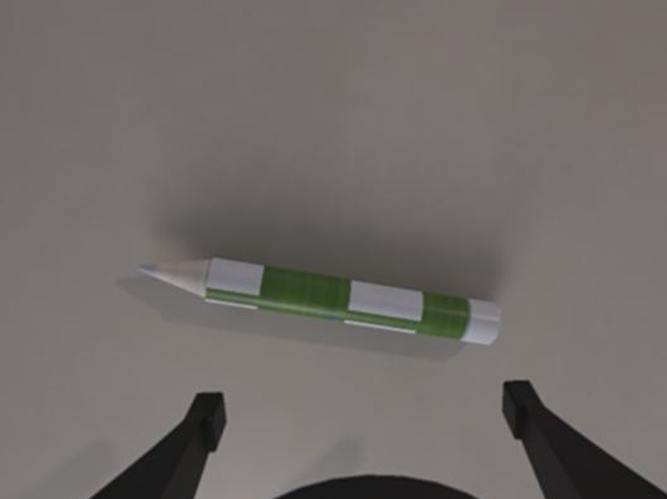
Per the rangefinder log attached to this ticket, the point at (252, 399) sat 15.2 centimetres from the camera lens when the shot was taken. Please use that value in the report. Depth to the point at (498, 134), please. 13.4 centimetres
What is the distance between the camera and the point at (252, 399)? 15.2 centimetres
